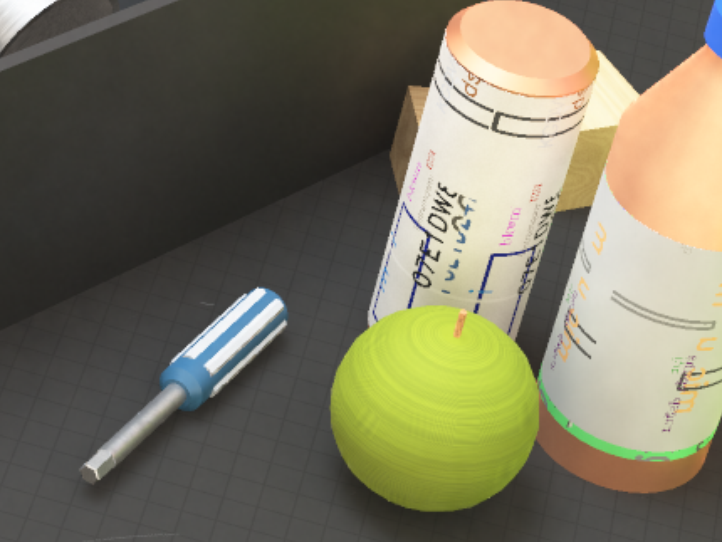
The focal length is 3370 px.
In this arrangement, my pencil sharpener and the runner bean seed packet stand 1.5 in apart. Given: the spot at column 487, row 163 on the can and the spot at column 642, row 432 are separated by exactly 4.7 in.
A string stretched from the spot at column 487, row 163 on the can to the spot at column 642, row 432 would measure 4.7 in.
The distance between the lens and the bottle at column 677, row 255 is 48.2 in.
